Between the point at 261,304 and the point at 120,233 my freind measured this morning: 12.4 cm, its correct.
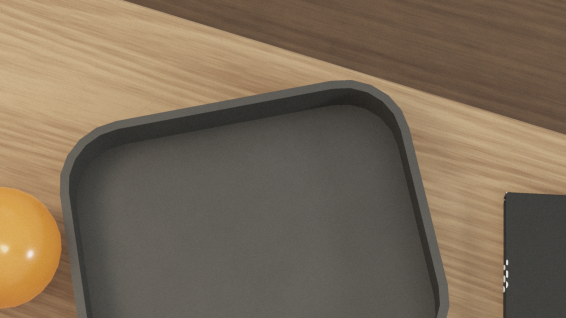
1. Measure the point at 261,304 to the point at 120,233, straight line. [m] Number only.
0.124
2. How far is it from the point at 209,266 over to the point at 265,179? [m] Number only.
0.084
